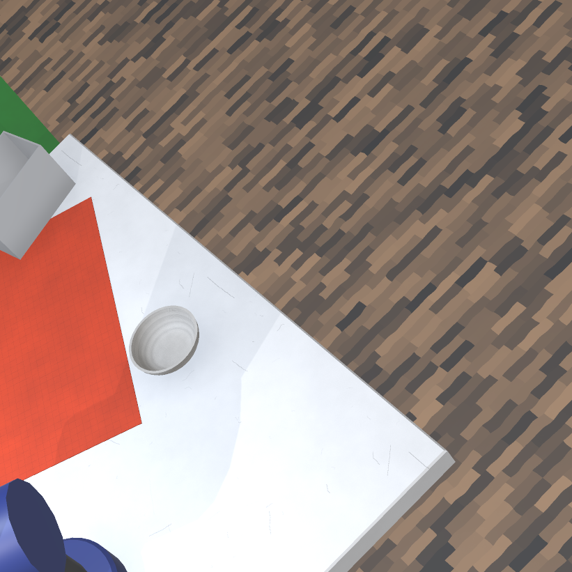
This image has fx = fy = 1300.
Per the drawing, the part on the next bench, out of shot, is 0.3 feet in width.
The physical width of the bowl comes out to 0.3 feet.
